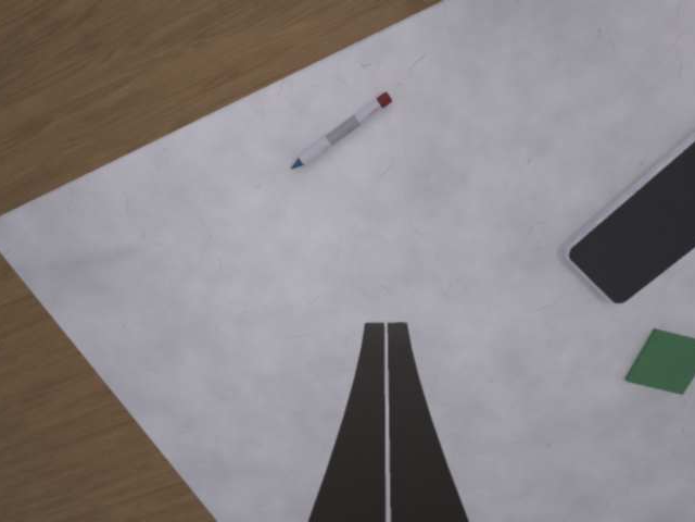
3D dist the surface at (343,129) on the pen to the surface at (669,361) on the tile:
344 millimeters
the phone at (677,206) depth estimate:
302 millimeters
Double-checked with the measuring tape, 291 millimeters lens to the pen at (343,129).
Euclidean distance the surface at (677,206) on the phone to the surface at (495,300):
144 millimeters
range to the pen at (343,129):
291 millimeters
